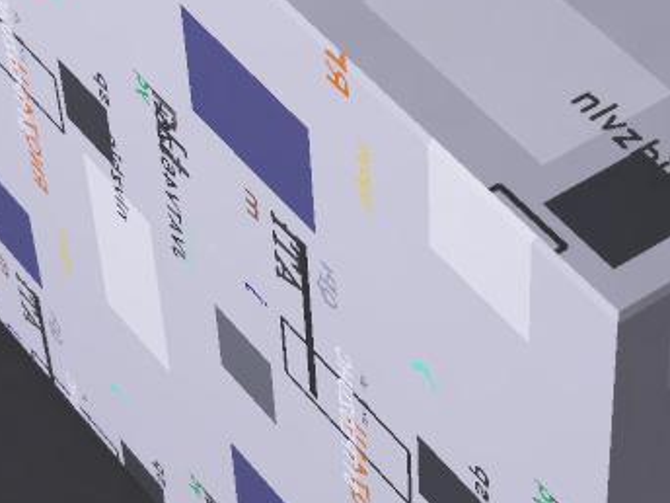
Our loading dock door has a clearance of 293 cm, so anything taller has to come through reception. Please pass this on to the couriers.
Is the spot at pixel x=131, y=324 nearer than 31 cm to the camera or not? no
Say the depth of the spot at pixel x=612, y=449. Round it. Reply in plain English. The depth is 30 cm.
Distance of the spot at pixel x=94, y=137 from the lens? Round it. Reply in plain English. Roughly 40 cm.
